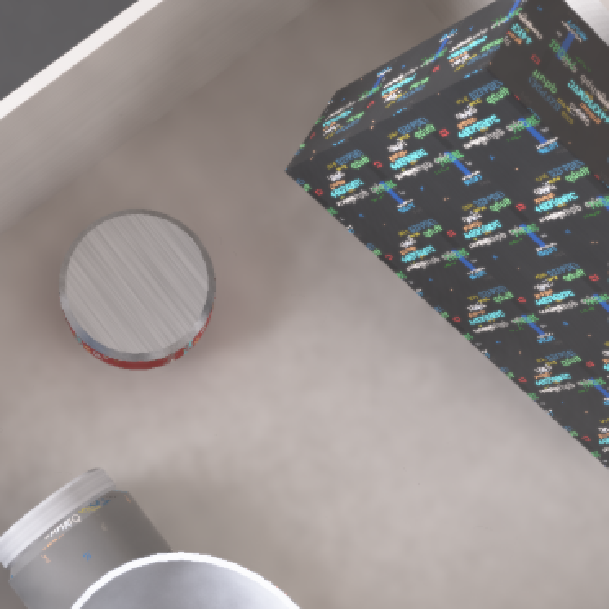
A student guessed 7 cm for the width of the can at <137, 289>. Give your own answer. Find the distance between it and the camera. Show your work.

Physical size ≈ 8.4 cm
Edge pixels: (59, 289), (214, 289)
Size in pixels = 214 - 59 = 155 px
Focal length ≈ 1560 px
Distance from the camera = focal length * physical size / size in pixels = 1560 * 8.4 / 155 = 84.5 cm
